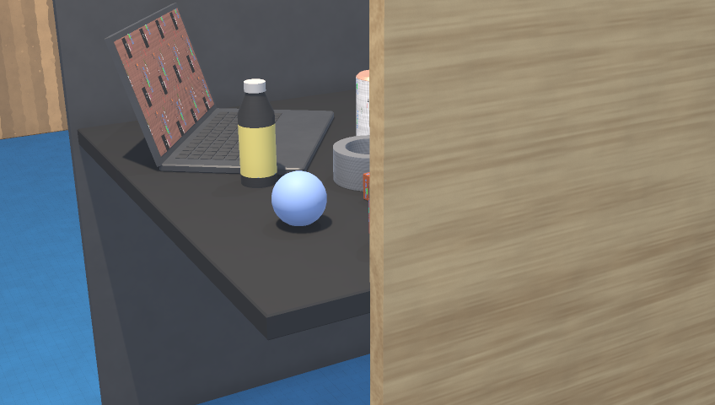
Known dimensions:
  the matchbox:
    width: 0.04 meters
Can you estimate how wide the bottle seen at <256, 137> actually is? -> 0.05 meters
